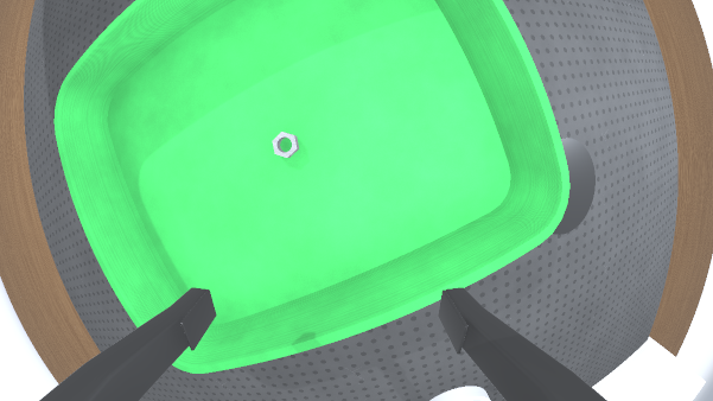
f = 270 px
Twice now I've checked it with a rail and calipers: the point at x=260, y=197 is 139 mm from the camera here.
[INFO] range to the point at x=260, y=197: 139 mm.
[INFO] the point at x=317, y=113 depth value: 132 mm.
